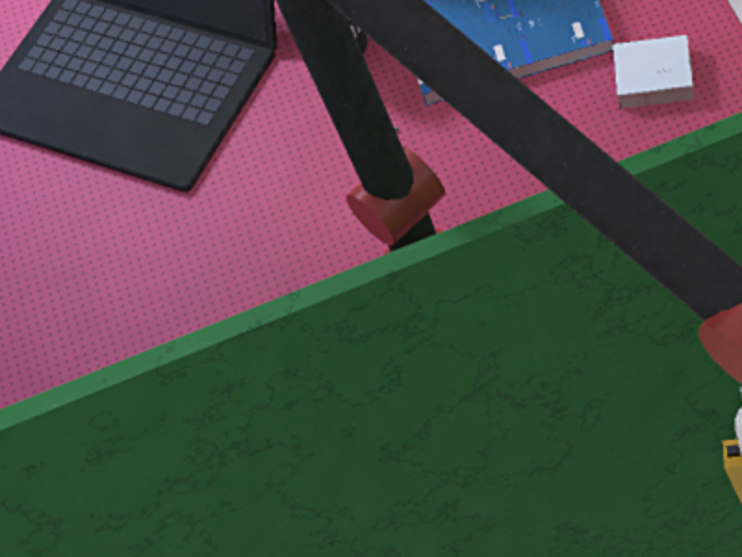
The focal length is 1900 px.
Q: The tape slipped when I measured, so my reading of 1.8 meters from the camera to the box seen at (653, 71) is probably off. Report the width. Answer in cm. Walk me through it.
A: Depth ≈ 208.7 cm
Opposite edges: (617, 76), (691, 67)
Size in pixels = √((691 - 617)² + (76 - 67)²) = 75 px
Actual size = depth · size in pixels / focal length = 208.7 · 75 / 1900 = 8.2 cm
